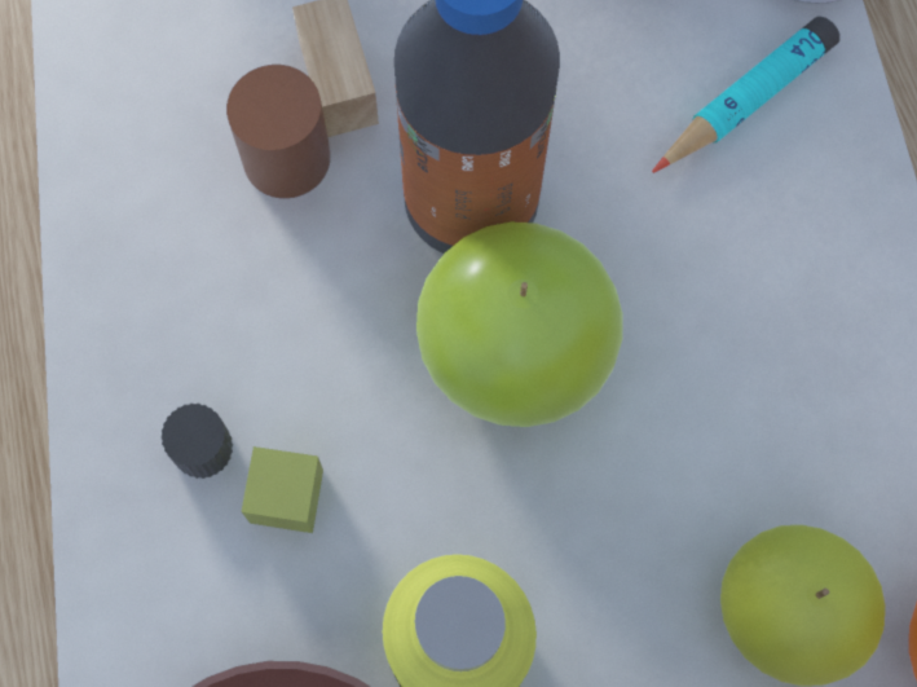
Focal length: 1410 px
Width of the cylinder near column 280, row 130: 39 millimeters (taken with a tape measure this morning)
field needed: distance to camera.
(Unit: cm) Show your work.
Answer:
Actual span ~ 3.9 cm (from the question)
Endpoints: (237, 145), (323, 117)
Apparent span = sqrt((323 - 237)**2 + (145 - 117)**2) = 90 px
Depth = focal length * actual span / apparent span = 1410 * 3.9 / 90 = 61.1 cm
